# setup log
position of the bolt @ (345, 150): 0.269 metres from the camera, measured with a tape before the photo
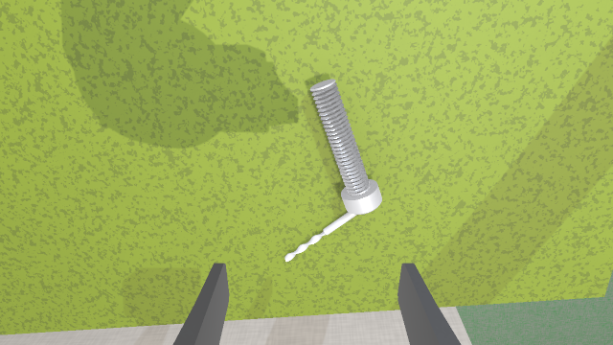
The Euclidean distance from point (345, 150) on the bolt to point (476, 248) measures 0.166 metres.
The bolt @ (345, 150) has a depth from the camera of 0.269 metres.
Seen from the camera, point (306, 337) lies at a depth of 0.885 metres.
